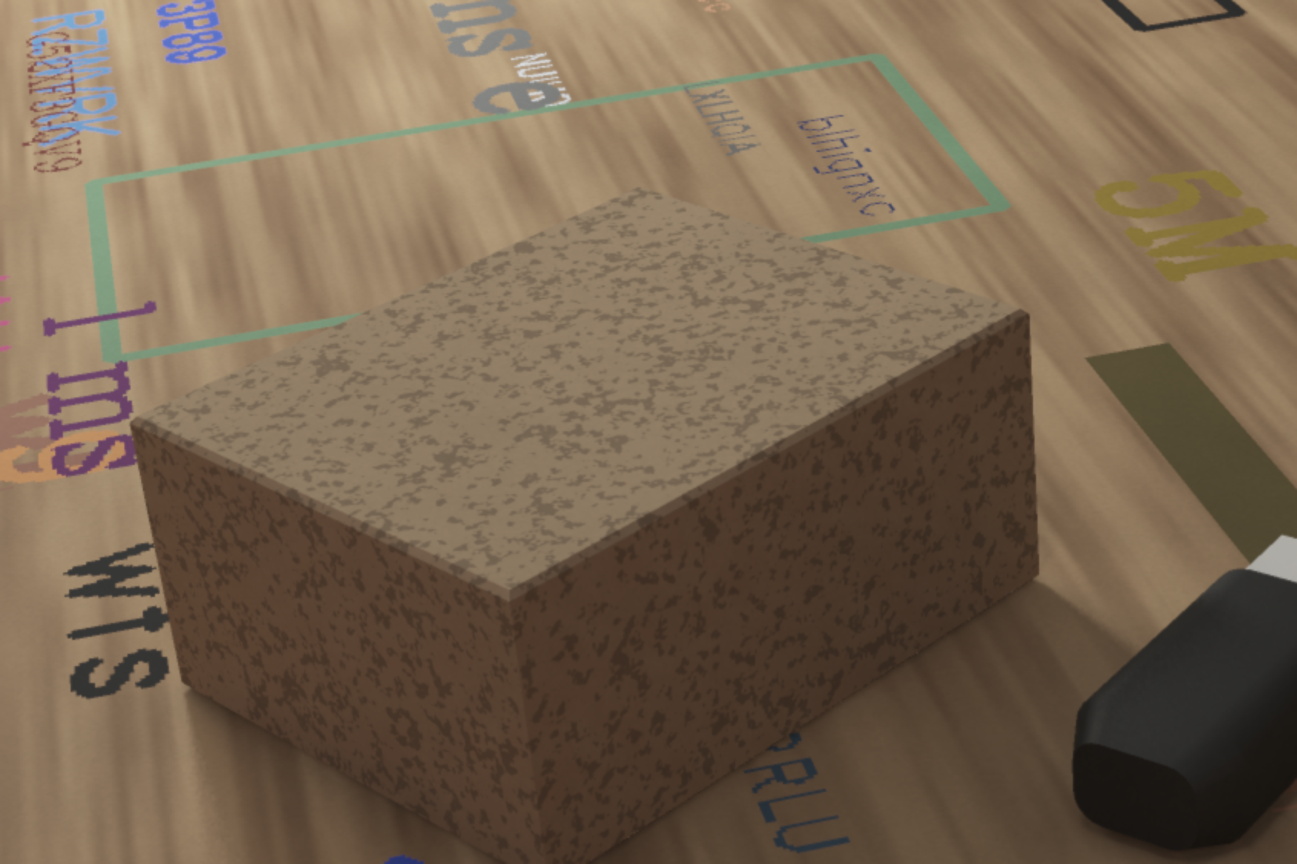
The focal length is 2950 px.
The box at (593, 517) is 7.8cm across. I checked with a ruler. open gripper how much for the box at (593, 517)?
7.8cm

